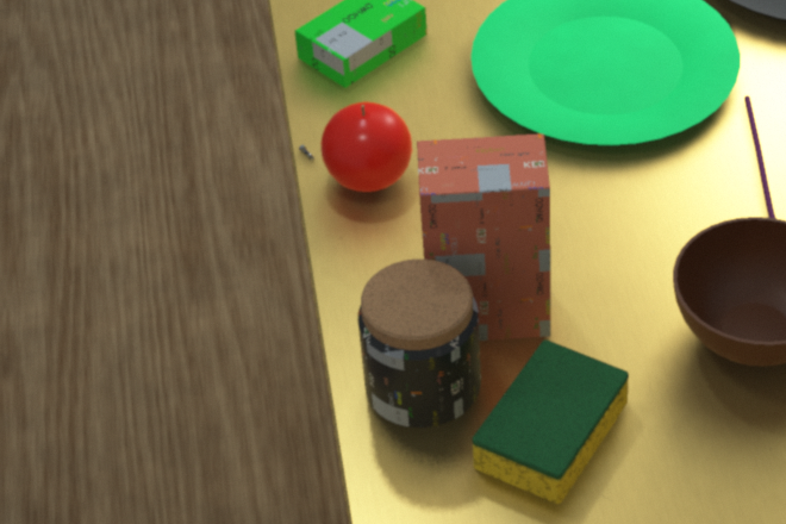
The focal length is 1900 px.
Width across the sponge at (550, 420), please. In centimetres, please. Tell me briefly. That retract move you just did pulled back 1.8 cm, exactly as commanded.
Maybe 8 cm.

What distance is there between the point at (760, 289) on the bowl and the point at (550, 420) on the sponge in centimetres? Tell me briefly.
Looks like 24 cm.

